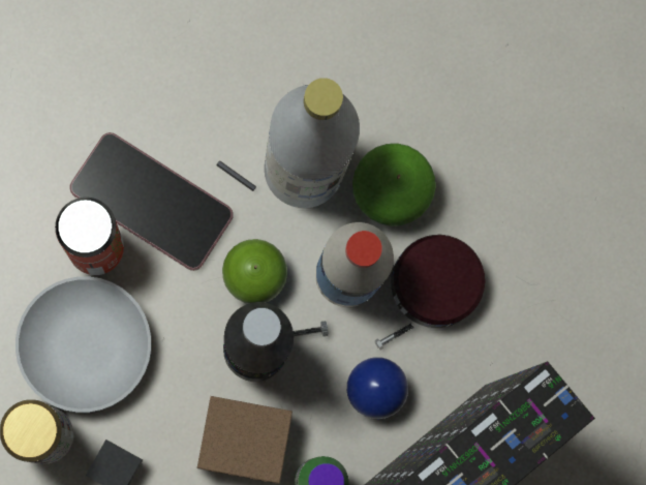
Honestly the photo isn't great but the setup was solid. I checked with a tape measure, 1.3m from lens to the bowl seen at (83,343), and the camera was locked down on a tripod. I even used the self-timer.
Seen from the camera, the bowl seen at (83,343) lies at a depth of 1.3m.
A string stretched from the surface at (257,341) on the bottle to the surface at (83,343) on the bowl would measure 0.2m.
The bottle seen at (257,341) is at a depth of 1.1m.
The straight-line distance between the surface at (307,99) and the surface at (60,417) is 0.3m.
